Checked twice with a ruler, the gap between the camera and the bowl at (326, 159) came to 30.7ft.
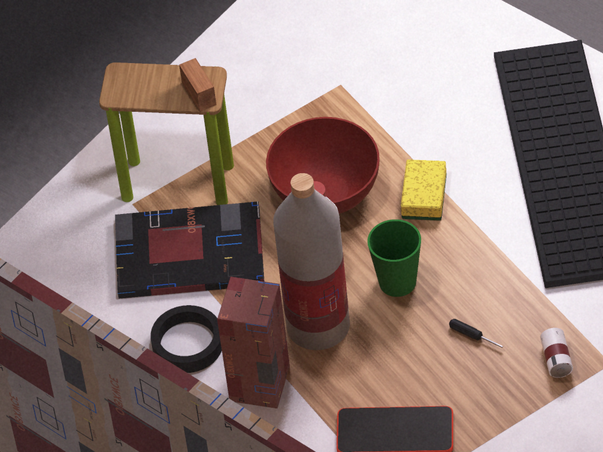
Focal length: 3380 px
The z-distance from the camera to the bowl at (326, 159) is 30.7ft.
